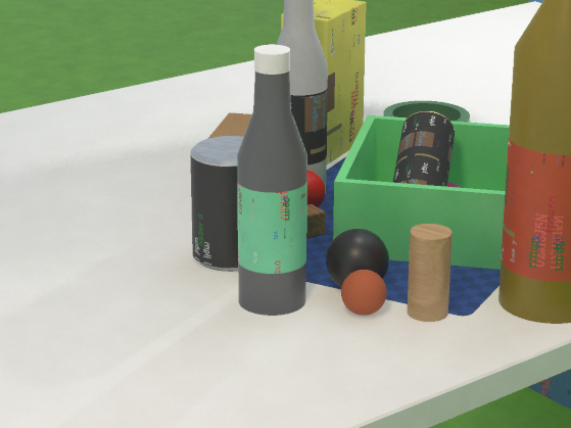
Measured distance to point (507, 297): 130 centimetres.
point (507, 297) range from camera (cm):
130
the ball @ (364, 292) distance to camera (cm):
127
